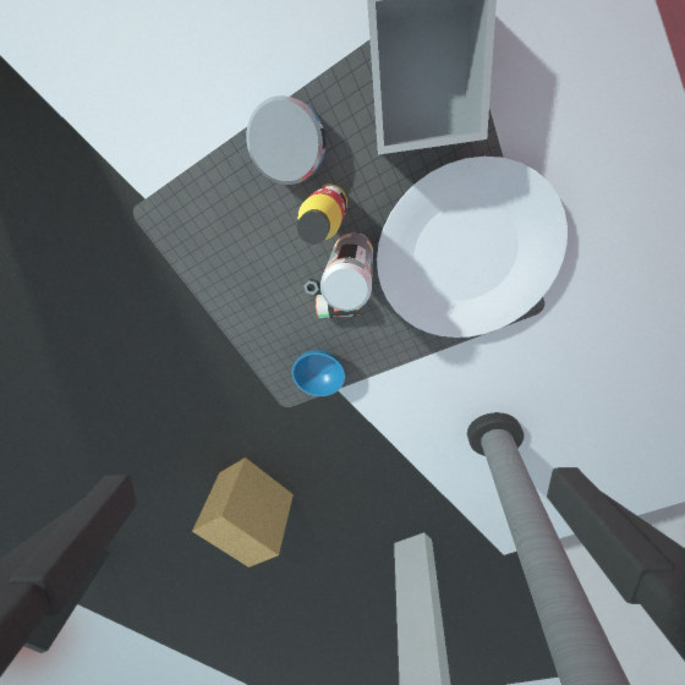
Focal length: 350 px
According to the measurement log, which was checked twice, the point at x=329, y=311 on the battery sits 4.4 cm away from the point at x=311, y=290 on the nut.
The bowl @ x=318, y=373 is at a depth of 57.4 cm.
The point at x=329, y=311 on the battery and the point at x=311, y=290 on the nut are 4.4 cm apart.
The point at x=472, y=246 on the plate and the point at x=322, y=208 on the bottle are 21.8 cm apart.
